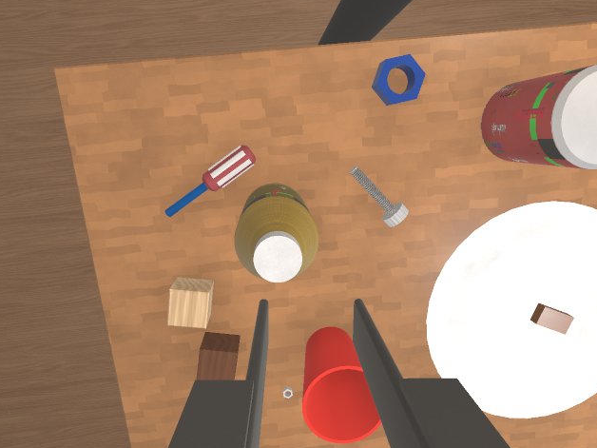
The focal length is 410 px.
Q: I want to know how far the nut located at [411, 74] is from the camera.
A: roughly 37.1 cm
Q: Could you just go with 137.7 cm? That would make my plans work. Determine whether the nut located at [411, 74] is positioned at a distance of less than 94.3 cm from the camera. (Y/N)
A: Y
